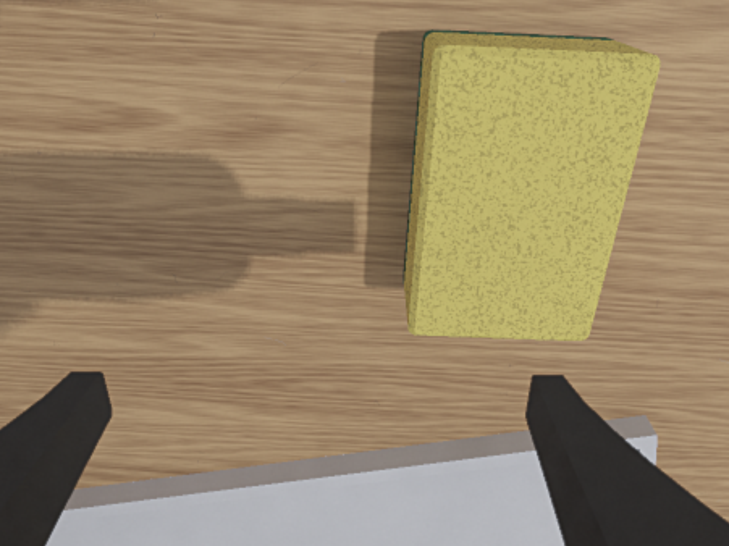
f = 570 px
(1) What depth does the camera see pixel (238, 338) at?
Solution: 23.2 cm
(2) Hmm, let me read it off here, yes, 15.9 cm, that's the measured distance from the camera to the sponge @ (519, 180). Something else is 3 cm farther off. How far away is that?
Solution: 18.9 cm
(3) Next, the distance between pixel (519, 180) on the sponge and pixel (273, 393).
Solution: 14.2 cm
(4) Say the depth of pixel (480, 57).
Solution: 14.2 cm
